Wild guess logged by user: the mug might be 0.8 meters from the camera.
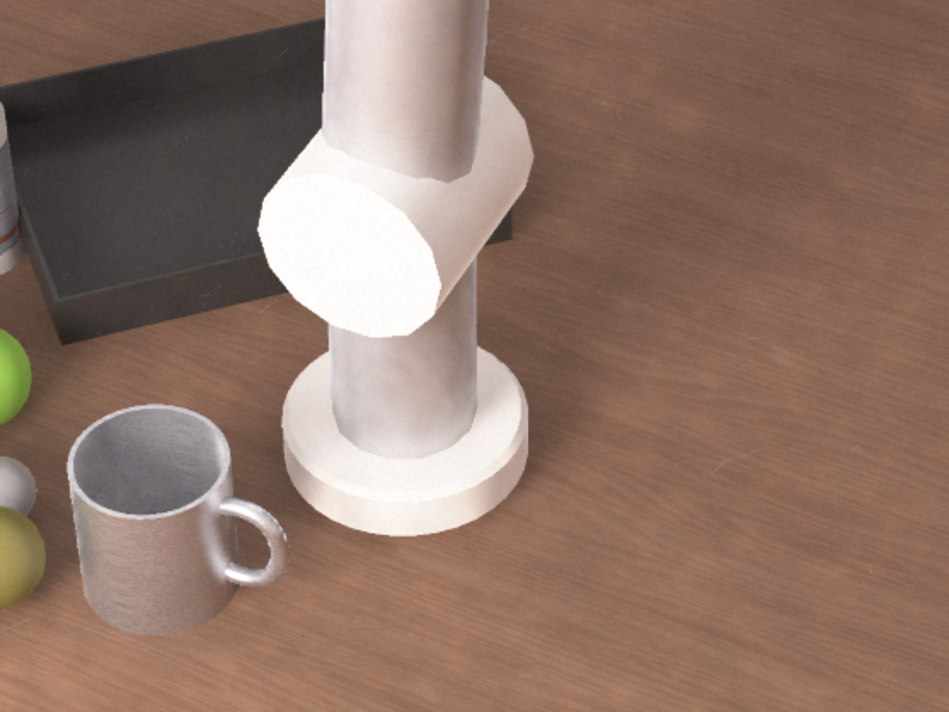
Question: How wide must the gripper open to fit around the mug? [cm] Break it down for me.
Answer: Distance from the camera ~ 168.0 cm
Endpoints: (80, 562), (231, 475)
Apparent size = sqrt((231 - 80)**2 + (562 - 475)**2) = 174 px
Focal length ~ 3130 px
Actual size = distance from the camera * apparent size / focal length = 168.0 * 174 / 3130 = 9.3 cm
